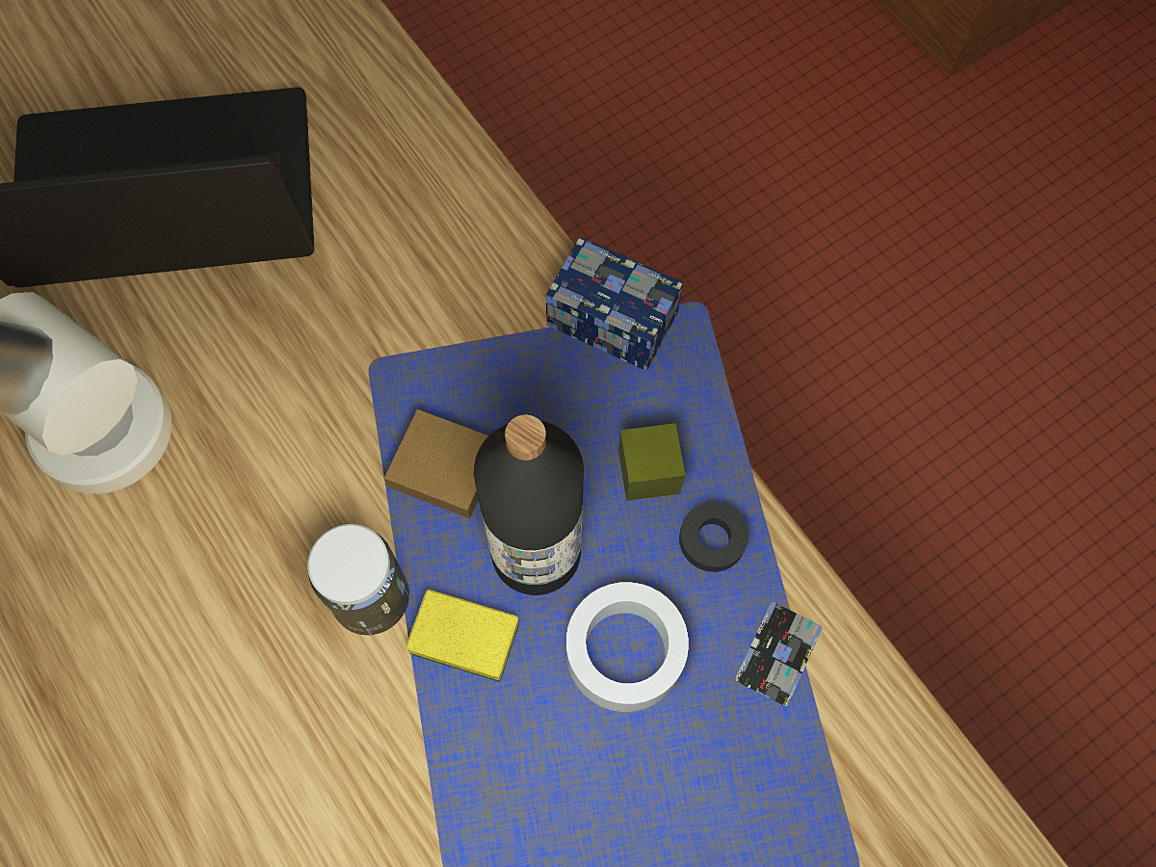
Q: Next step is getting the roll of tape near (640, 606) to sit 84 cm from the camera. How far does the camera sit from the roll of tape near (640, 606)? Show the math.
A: True span ≈ 11.1 cm
Opposite edges: (566, 646), (688, 646)
Span in pixels = 688 - 566 = 122 px
Focal length ≈ 1170 px
Distance from the camera = focal length × true span / span in pixels = 1170 × 11.1 / 122 = 106.5 cm
